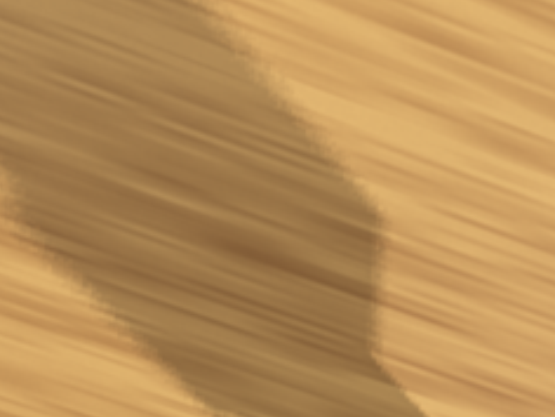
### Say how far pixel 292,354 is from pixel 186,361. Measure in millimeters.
14

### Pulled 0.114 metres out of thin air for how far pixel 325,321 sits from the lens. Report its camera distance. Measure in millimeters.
120

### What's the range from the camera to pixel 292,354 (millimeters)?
122

